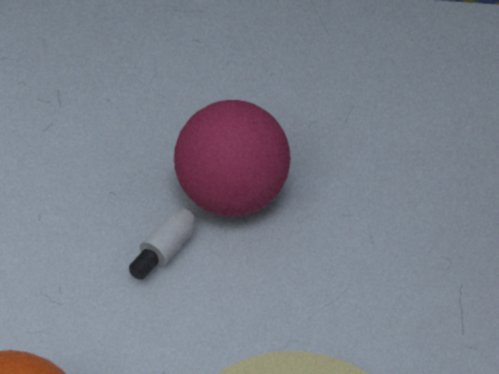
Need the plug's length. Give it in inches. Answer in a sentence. The overall length of the plug works out to 1.7 inches.
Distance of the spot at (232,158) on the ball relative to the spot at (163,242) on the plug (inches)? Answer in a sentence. The 3D distance between the spot at (163,242) on the plug and the spot at (232,158) on the ball comes to 2 inches.
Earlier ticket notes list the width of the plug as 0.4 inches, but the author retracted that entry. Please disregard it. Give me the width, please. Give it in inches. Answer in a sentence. The true width of the plug is 0.6 inches.
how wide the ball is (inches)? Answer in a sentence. The width of the ball is 2.2 inches.
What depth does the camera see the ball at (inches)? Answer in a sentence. The ball sits 17.9 inches from the camera.
